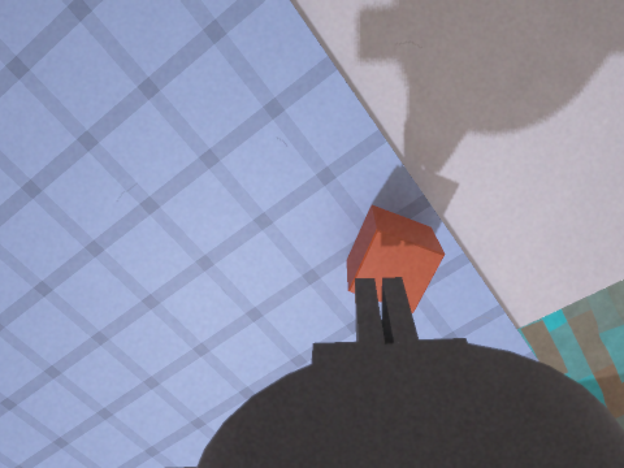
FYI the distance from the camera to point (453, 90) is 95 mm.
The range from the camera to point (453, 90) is 95 mm.
